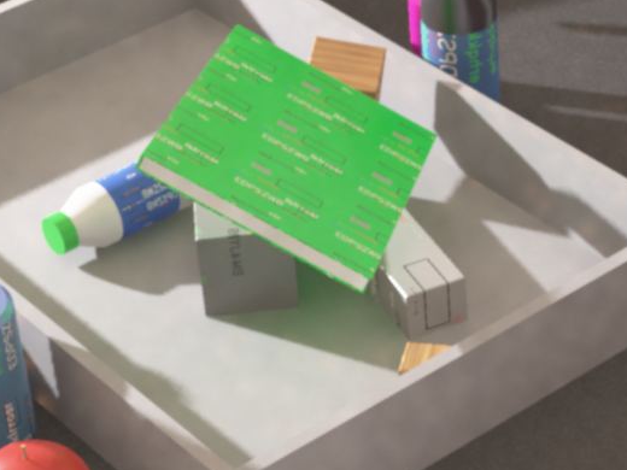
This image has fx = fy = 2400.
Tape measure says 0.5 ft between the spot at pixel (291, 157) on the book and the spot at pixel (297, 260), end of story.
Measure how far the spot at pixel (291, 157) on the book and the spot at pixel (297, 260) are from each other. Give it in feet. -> 0.5 ft
